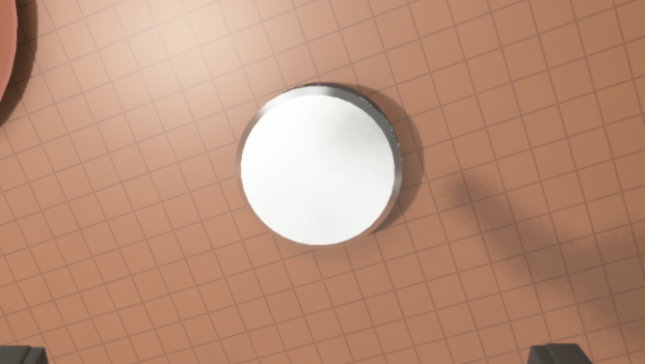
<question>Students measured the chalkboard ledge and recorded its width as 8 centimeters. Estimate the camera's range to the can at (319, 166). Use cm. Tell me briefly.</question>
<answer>Looks like 30 centimeters.</answer>
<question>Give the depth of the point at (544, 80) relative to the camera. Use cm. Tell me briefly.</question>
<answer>32 centimeters from the camera.</answer>
